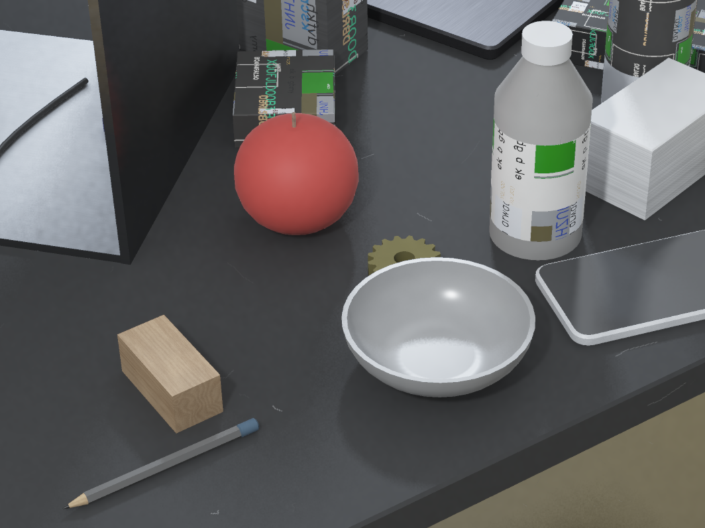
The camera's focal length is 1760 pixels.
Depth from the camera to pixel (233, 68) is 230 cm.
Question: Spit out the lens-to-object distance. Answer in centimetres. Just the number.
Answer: 230

